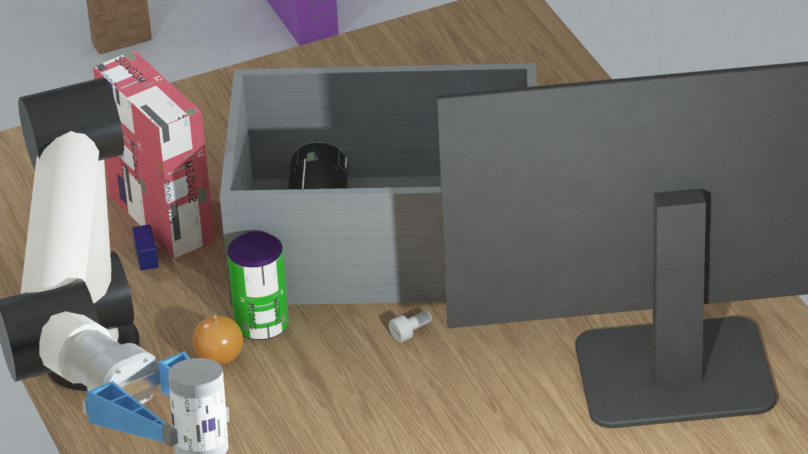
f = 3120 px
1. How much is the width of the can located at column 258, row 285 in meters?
0.06 meters.
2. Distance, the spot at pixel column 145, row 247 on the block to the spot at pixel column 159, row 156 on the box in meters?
0.13 meters.
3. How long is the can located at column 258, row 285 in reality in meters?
0.13 meters.
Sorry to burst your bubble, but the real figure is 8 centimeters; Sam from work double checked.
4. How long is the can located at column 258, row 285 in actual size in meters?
0.08 meters.
